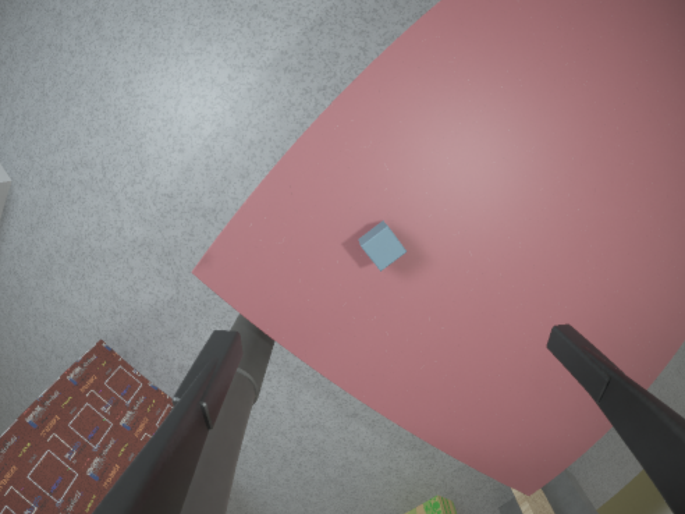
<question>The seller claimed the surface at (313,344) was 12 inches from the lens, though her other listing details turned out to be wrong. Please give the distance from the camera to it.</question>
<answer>18.1 inches</answer>
